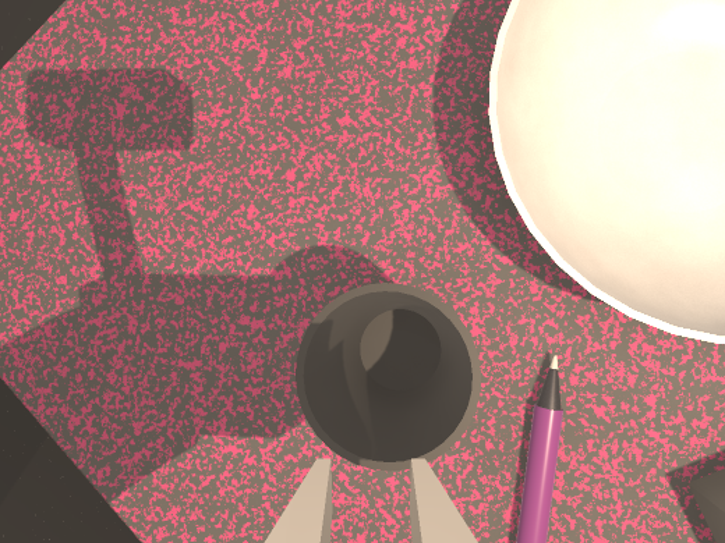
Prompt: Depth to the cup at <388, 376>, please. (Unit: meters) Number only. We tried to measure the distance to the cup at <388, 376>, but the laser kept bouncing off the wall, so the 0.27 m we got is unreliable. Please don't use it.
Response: 0.289

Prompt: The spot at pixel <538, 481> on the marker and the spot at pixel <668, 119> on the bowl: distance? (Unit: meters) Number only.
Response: 0.183

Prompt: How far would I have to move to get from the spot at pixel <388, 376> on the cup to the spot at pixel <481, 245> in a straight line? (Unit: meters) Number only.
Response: 0.08

